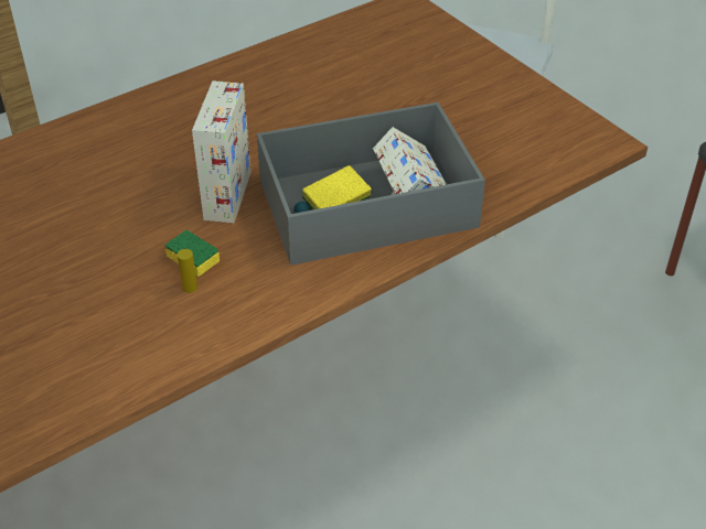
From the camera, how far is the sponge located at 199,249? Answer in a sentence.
The camera sees the sponge located at 199,249 at a depth of 1.97 m.
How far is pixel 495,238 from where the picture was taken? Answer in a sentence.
The depth of pixel 495,238 is 3.2 m.
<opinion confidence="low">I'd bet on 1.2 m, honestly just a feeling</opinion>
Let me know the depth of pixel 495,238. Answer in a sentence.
In camera coordinates, pixel 495,238 has a depth of 3.2 m.
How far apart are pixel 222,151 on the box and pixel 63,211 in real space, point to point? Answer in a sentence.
In the real scene, pixel 222,151 on the box and pixel 63,211 are separated by 0.38 m, point to point.
